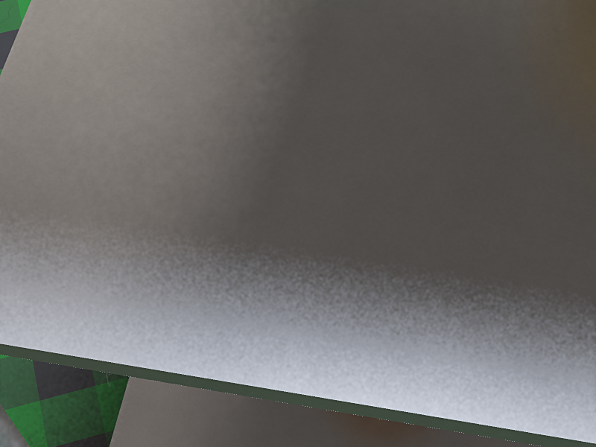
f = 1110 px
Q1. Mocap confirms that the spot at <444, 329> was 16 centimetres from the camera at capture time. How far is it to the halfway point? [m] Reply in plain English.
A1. That comes to 0.08m.

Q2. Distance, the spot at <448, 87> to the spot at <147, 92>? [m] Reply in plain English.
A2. The 3D distance between the spot at <448, 87> and the spot at <147, 92> comes to 0.05m.

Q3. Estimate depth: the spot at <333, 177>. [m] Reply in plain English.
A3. The distance between the lens and the spot at <333, 177> is 0.174m.

